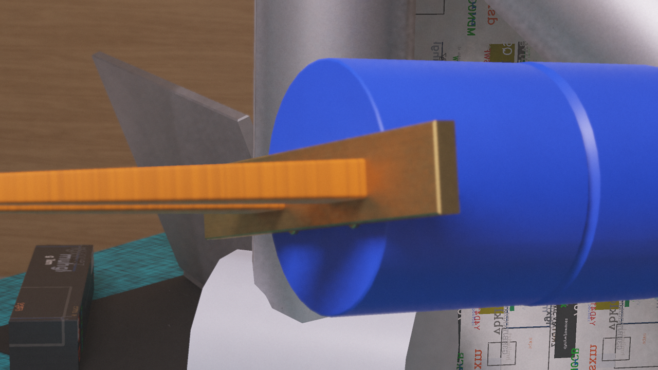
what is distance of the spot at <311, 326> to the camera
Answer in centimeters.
64.7cm
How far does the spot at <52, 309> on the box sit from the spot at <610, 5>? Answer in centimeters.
60cm
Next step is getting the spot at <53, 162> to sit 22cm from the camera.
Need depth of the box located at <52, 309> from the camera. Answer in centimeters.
102.6cm
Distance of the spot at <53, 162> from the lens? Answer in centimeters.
430cm
